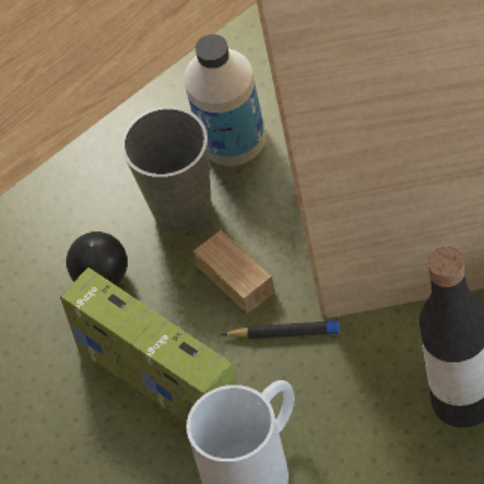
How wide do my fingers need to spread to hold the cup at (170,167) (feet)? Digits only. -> 0.2
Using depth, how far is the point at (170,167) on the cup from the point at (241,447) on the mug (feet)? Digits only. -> 1
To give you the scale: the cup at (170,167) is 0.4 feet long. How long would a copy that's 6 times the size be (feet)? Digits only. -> 2.4
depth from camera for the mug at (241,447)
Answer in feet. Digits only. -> 8.9
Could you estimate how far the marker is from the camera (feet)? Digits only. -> 9.1
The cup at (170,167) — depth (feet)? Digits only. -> 9.4
